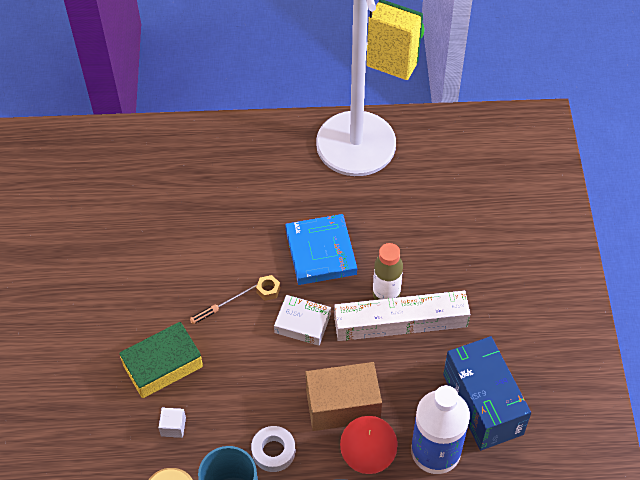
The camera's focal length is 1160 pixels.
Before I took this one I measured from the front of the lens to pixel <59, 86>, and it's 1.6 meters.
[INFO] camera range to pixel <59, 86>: 1.6 meters
